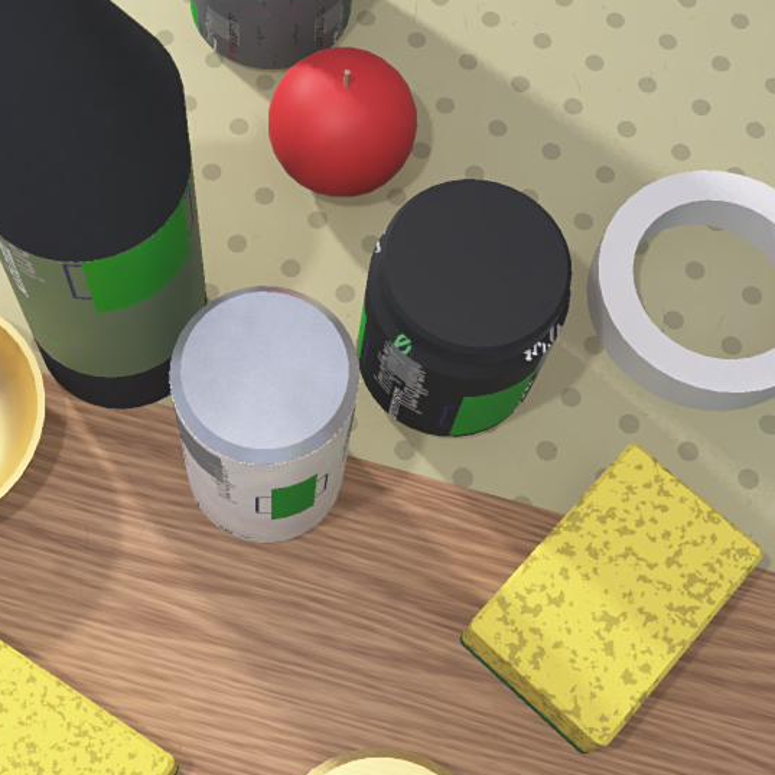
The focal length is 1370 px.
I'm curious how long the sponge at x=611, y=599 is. 10.7 centimeters
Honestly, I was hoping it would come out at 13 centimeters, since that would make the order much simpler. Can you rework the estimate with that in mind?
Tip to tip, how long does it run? 10.7 centimeters
